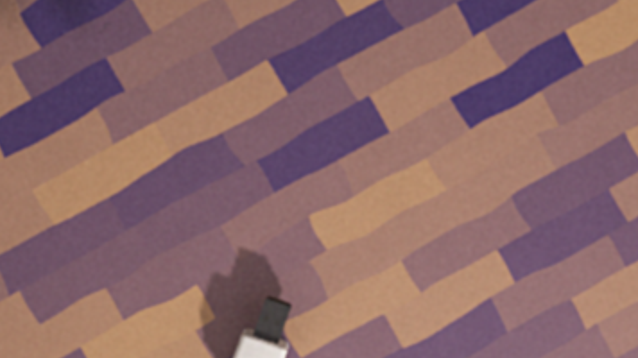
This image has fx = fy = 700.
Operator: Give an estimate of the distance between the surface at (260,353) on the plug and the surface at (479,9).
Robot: ~12.4 centimetres
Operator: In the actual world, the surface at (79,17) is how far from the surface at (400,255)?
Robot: ~12.2 centimetres
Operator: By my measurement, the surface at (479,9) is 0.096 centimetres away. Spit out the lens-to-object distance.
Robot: It looks closer to 21.8 centimetres, so I'd double-check that 0.096 centimetres.
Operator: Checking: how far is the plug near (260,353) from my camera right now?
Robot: ~20.1 centimetres
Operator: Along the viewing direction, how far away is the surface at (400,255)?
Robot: ~21.4 centimetres
